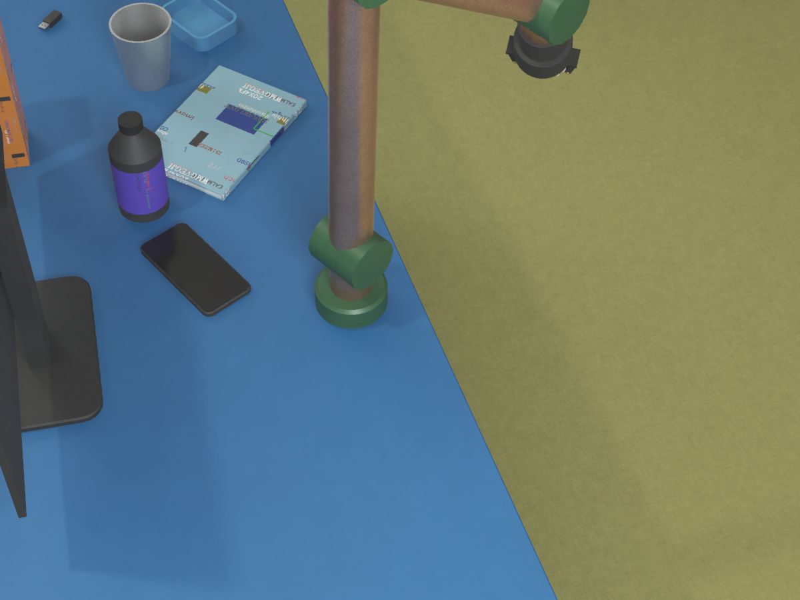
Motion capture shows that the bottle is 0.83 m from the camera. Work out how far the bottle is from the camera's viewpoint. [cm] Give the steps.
Depth = 83.0 cm (given)
There's nothing to calculate: the depth is 83.0 cm.
